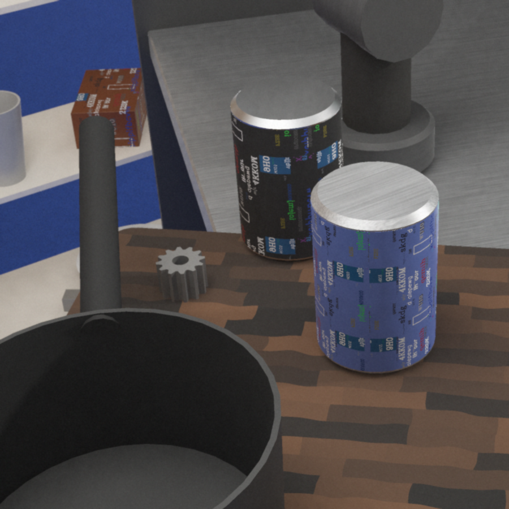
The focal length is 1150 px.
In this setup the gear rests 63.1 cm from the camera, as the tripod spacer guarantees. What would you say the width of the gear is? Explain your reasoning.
Distance from the camera ≈ 63.1 cm (your figure)
Opposite edges: (158, 277), (205, 272)
Apparent span = sqrt((205 - 158)^2 + (277 - 272)^2) = 47 px
Actual span = distance from the camera * apparent span / focal length = 63.1 * 47 / 1150 = 2.6 cm
